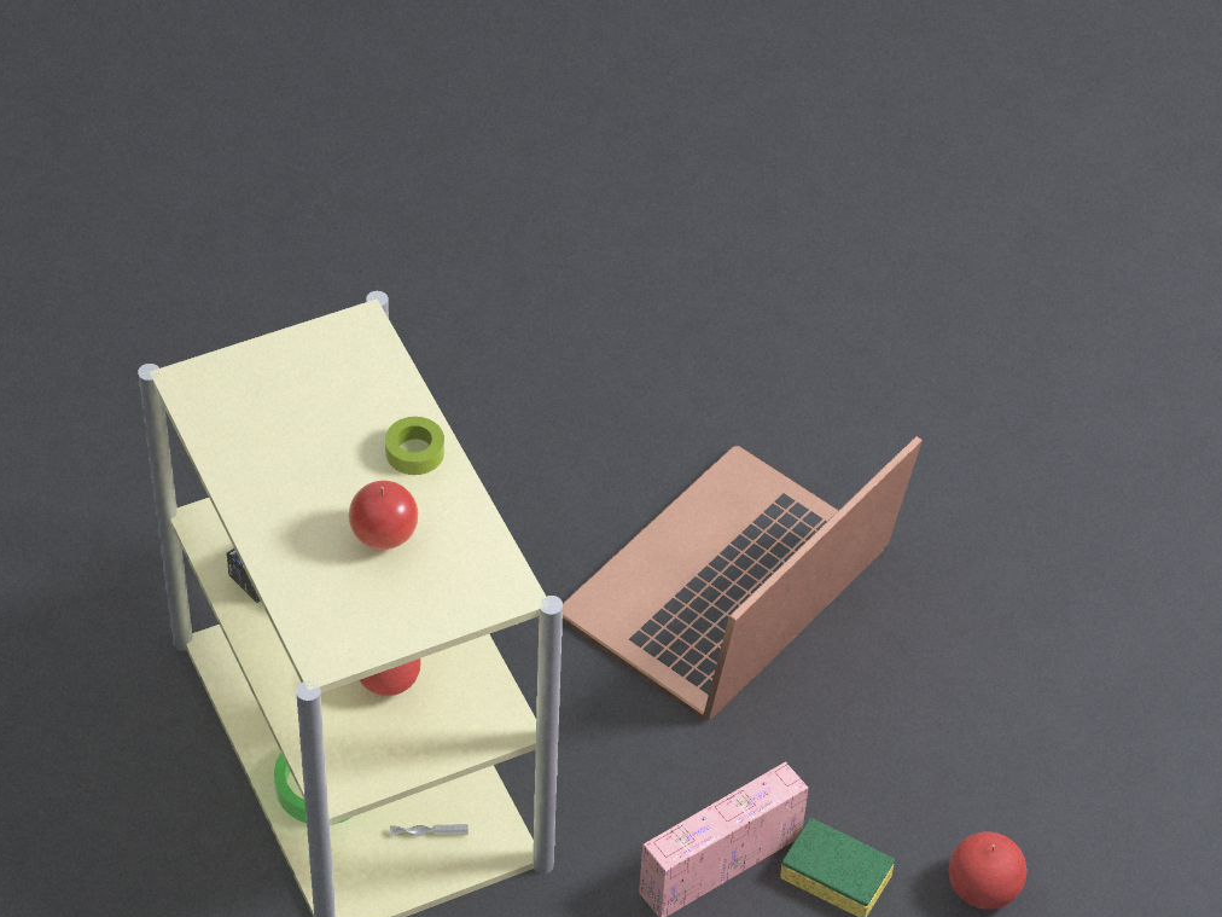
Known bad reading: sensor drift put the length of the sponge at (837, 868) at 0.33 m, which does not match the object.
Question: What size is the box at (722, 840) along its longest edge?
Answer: about 0.19 m

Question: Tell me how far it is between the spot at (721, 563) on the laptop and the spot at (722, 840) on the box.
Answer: about 0.4 m

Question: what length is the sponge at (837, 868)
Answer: about 0.1 m

